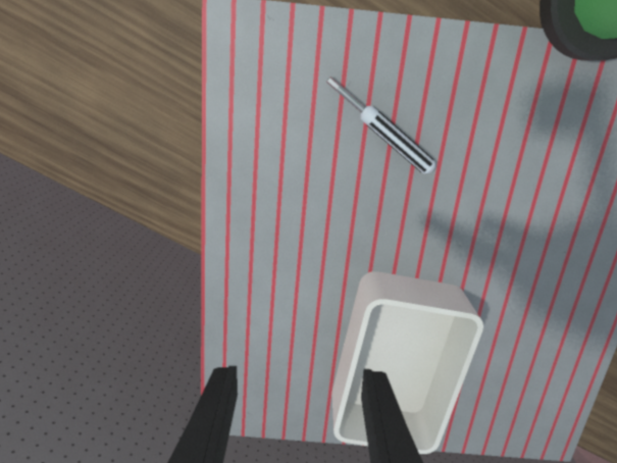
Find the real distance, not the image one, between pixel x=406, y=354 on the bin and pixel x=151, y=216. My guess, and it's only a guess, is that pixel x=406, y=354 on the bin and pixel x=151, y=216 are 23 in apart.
~11.1 in.
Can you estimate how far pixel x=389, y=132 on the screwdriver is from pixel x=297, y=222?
~4.5 in.
